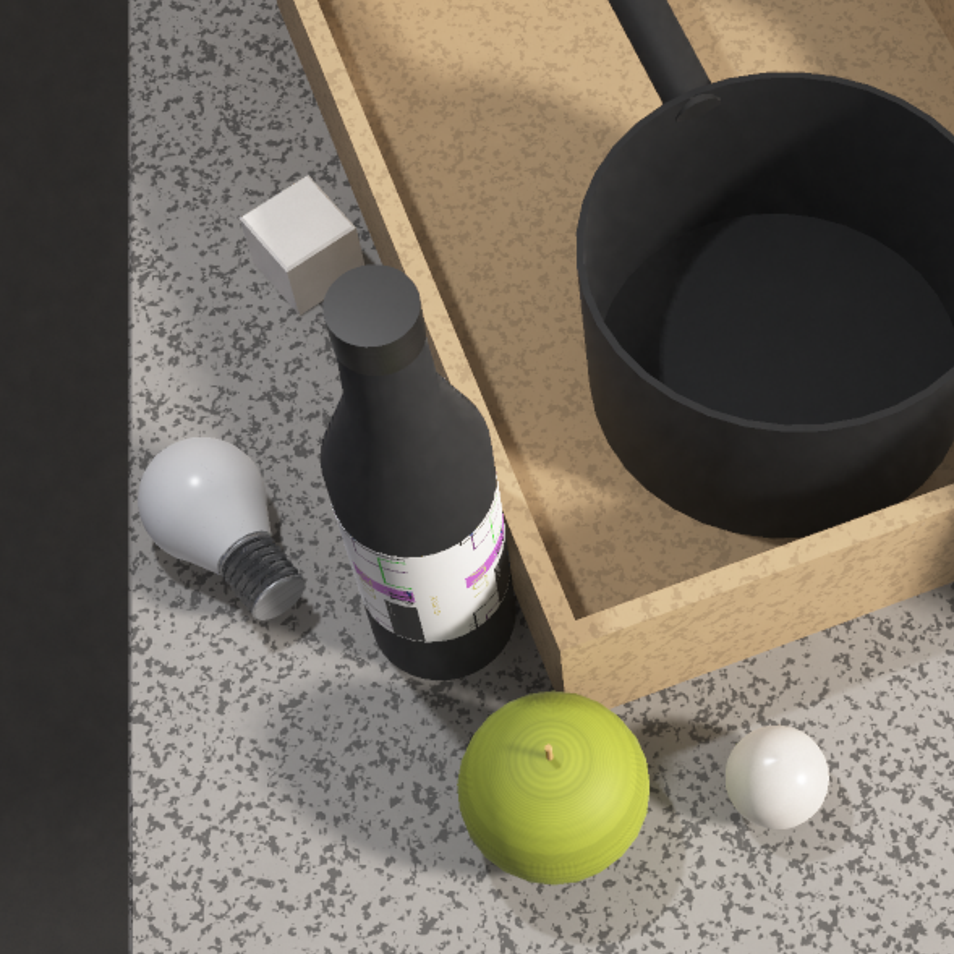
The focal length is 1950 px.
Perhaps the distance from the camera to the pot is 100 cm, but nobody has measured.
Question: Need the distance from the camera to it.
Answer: roughly 86.6 cm

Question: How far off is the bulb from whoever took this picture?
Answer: roughly 77.7 cm

